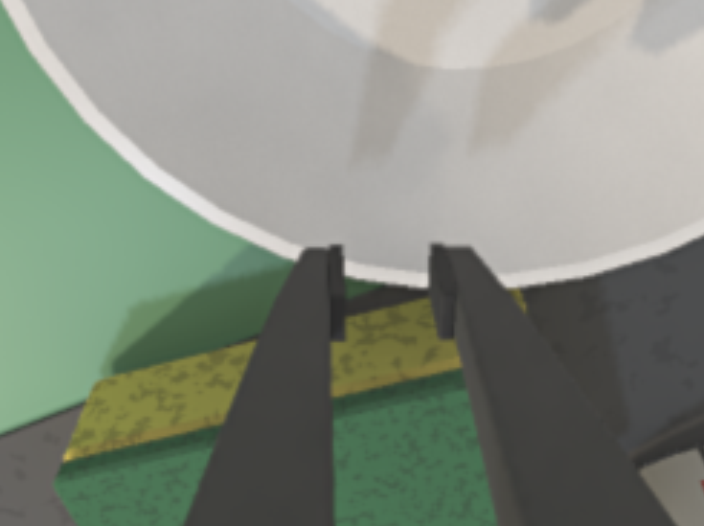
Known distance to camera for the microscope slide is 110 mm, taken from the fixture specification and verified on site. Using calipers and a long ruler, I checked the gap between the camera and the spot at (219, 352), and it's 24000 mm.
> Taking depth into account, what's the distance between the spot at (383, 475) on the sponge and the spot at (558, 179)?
66 mm.
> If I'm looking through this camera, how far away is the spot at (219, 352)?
It looks closer to 188 mm, so I'd double-check that 24000 mm.
